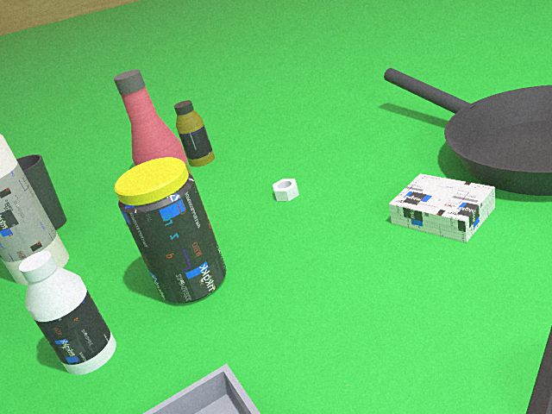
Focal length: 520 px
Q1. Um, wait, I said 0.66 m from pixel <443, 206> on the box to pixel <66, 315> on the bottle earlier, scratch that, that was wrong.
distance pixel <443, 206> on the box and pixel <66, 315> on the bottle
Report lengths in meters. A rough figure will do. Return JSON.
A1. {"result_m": 0.4}

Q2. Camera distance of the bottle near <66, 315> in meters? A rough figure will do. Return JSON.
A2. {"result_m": 0.49}

